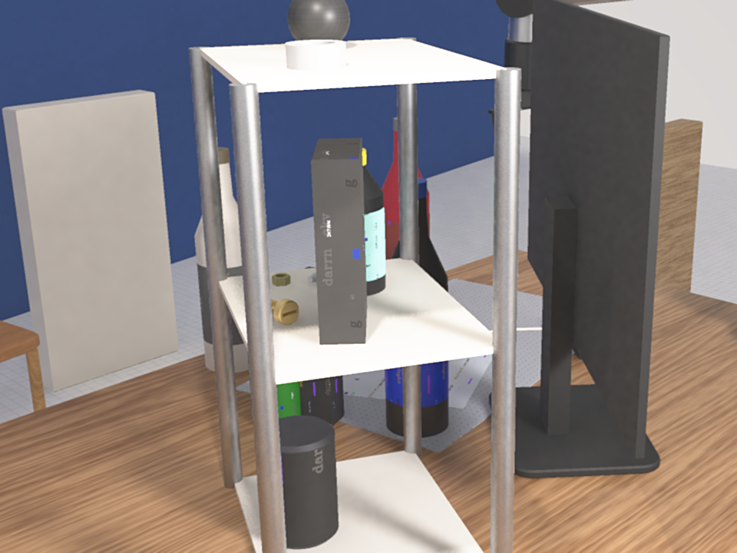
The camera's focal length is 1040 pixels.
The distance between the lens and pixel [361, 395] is 133.7 cm.
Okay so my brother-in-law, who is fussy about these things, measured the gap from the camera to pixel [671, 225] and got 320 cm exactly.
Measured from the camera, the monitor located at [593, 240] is 103.4 cm away.
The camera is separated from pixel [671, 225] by 320 cm.
